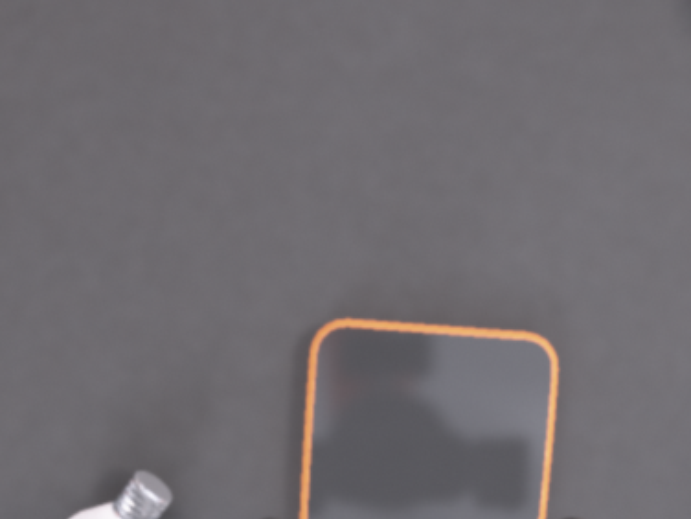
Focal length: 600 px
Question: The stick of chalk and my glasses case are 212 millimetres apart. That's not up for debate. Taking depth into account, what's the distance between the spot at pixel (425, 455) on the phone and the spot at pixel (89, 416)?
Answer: 112 millimetres

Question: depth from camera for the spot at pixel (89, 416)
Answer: 185 millimetres

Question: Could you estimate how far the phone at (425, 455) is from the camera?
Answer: 168 millimetres

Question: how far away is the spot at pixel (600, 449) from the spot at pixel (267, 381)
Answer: 108 millimetres

